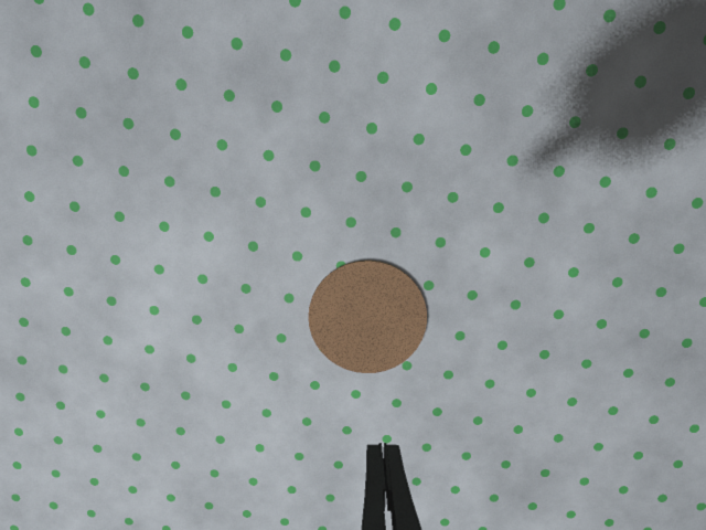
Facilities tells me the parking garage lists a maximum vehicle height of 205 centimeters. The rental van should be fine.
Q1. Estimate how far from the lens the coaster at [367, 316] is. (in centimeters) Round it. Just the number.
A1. 38

